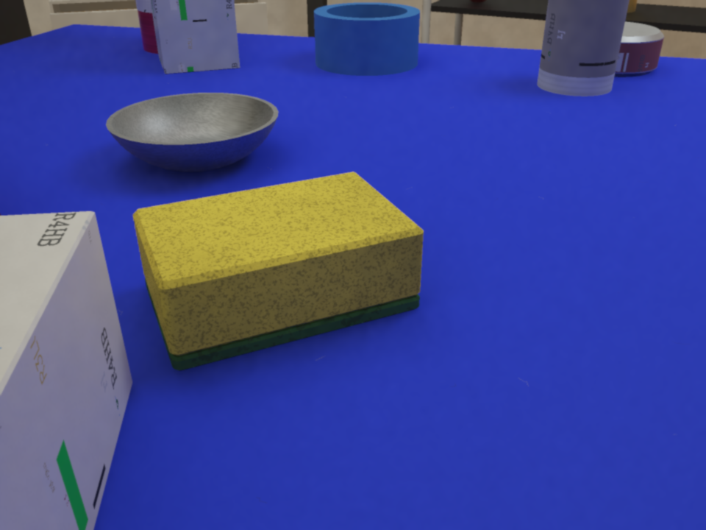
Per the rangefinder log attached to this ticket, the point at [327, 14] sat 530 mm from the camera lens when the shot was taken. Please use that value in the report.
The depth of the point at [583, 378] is 205 mm.
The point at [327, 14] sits 530 mm from the camera.
